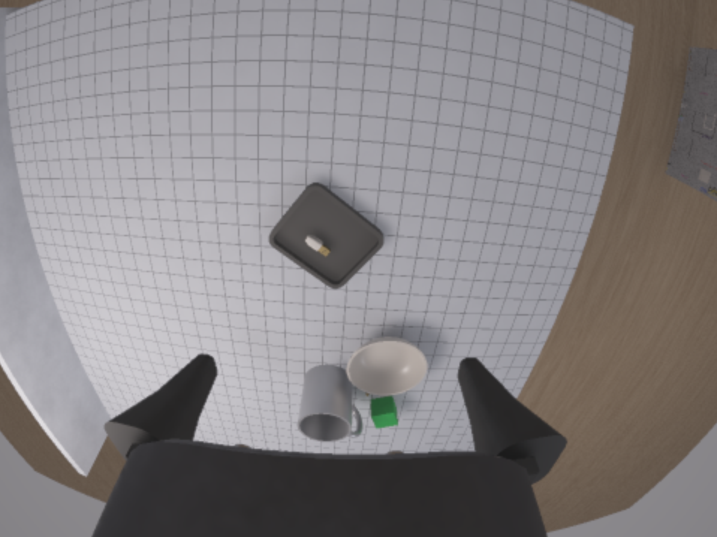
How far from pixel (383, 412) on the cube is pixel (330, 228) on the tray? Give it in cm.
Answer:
About 29.5 centimetres
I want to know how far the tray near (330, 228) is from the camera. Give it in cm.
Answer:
About 40.1 centimetres
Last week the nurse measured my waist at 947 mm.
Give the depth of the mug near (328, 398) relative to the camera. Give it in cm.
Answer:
About 46 centimetres
